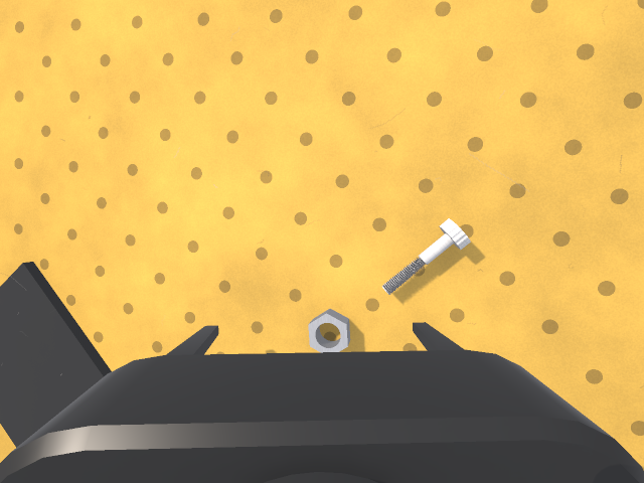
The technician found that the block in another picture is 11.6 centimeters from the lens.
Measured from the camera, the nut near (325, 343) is 17.7 centimeters away.
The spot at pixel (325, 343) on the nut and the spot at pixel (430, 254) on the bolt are 6.9 centimeters apart.
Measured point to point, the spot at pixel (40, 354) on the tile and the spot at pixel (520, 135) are 29.3 centimeters apart.
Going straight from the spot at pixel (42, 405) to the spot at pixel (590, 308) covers 30.8 centimeters.
